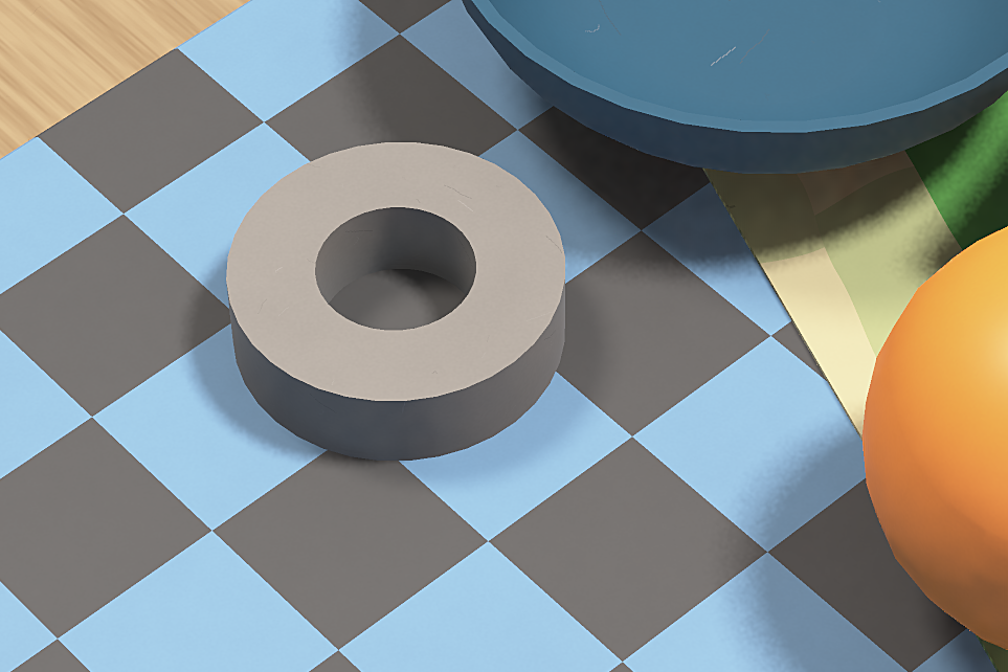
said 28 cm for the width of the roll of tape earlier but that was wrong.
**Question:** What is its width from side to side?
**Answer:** 6.6 cm

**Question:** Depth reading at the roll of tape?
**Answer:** 72.1 cm

